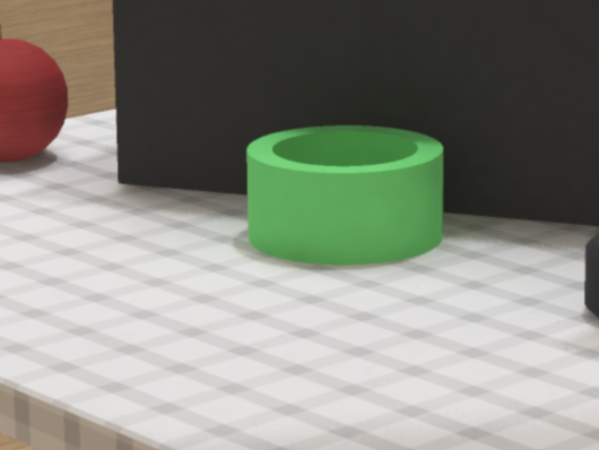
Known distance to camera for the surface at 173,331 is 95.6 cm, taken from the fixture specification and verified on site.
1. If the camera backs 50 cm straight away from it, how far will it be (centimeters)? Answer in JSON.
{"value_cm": 145.6}
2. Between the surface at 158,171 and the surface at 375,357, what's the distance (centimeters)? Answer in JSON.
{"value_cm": 25.3}
